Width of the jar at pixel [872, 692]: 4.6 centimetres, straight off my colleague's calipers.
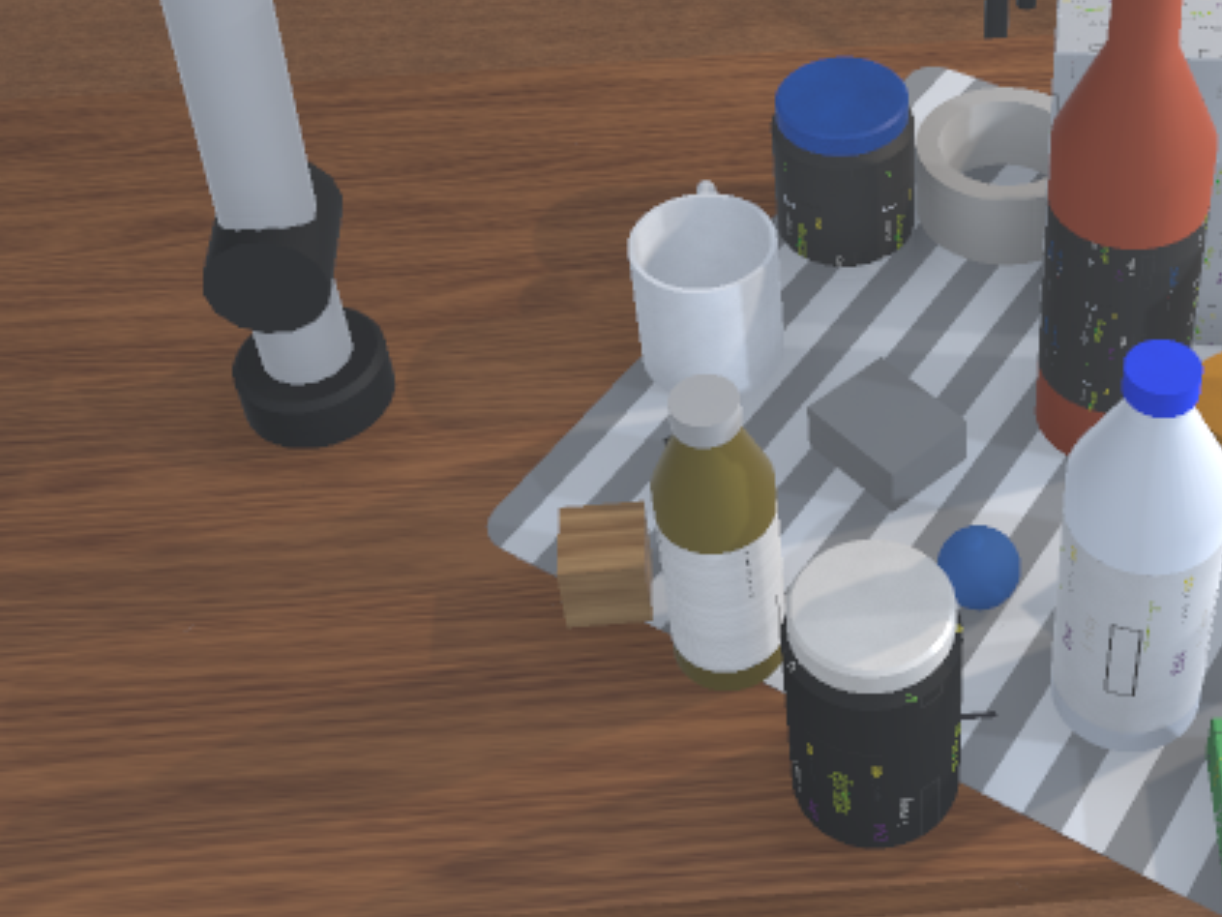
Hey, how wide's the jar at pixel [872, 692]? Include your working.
Physical size = 4.6 cm, as given
There's nothing to calculate: the width is 4.6 cm.
